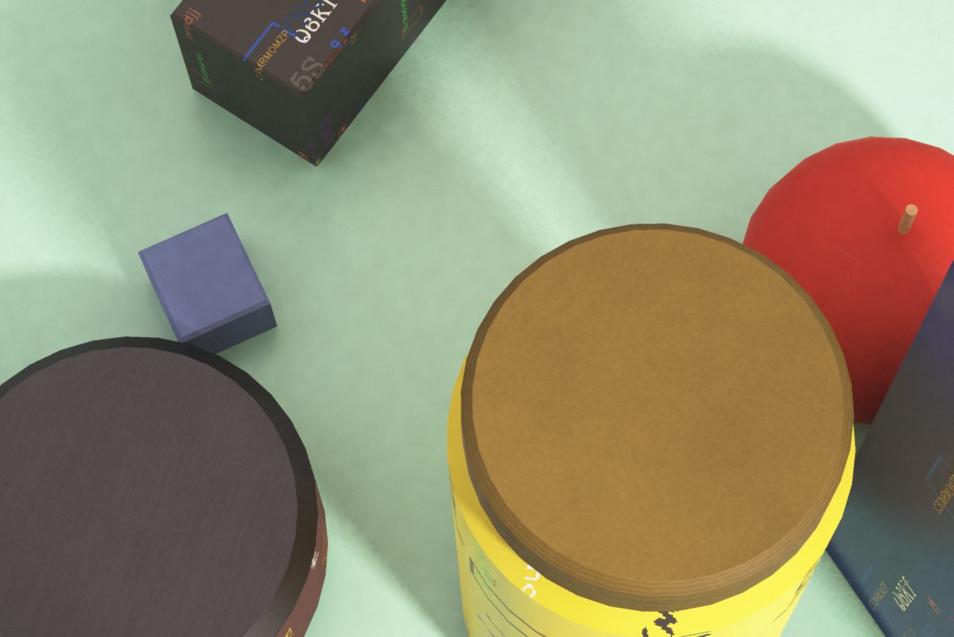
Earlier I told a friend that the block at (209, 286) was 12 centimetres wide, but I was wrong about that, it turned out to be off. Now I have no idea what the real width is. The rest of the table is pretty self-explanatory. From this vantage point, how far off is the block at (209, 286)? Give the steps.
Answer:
Physical span ≈ 2.3 cm
Endpoints: (163, 308), (252, 268)
Span in pixels = √((252 - 163)² + (308 - 268)²) = 98 px
Focal length ≈ 2160 px
Depth = focal length · physical span / span in pixels = 2160 · 2.3 / 98 = 50.7 cm
